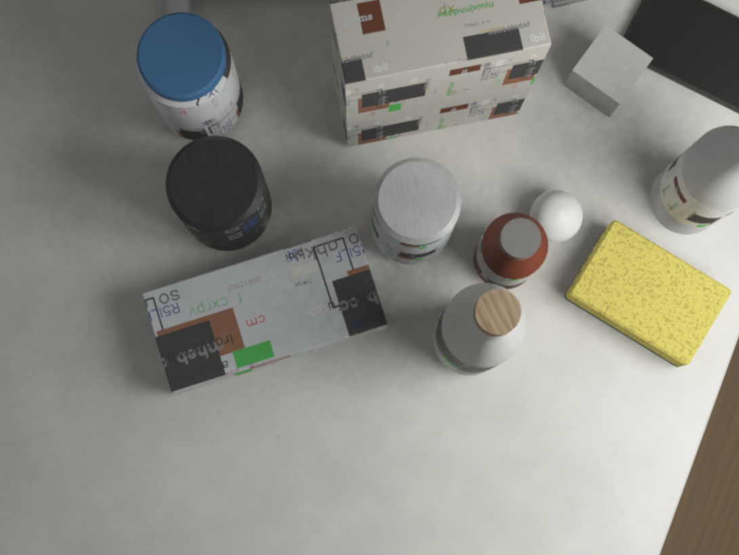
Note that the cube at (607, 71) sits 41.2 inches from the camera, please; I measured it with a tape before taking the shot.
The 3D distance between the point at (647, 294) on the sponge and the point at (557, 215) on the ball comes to 3.6 inches.
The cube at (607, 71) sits 41.2 inches from the camera.
